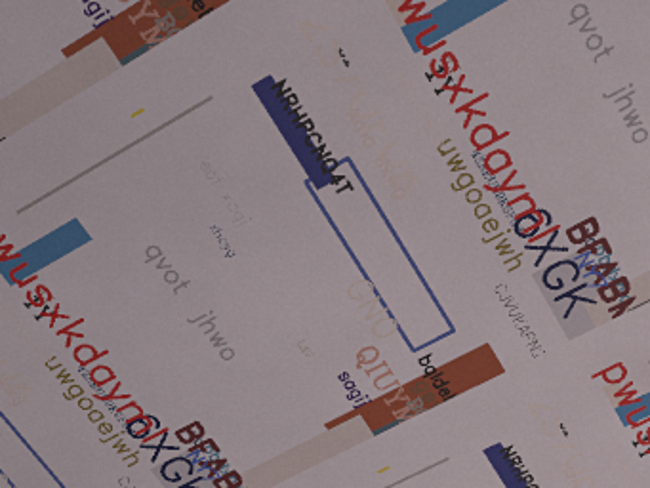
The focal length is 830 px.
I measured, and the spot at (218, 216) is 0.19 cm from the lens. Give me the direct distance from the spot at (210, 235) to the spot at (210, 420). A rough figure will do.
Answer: Around 0.05 m, point to point.
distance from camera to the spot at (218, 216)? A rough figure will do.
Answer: I think there's been a mix-up: it looks like 0.19 m, not 0.19 cm.
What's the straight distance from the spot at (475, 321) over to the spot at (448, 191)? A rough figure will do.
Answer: Looks like 0.03 m.
